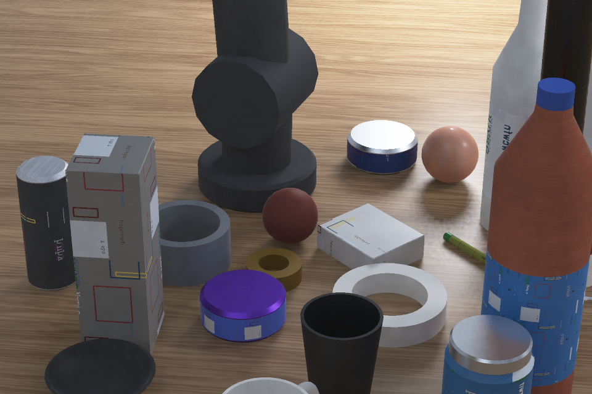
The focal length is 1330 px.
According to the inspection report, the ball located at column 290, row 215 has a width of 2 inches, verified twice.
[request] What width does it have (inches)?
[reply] 2 inches wide.
